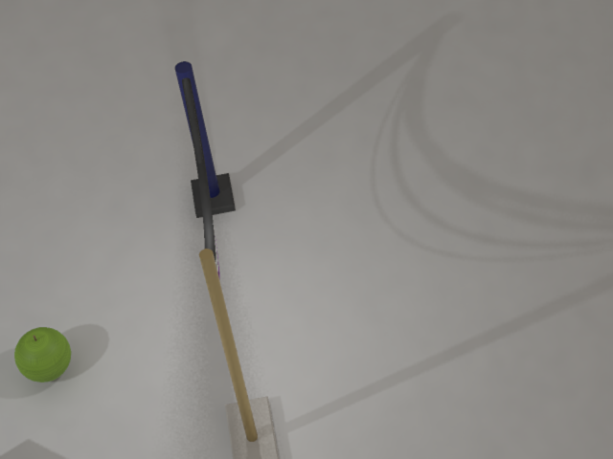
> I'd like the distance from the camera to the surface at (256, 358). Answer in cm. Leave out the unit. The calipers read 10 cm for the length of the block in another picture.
156
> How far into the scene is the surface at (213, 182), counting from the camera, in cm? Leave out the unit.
170
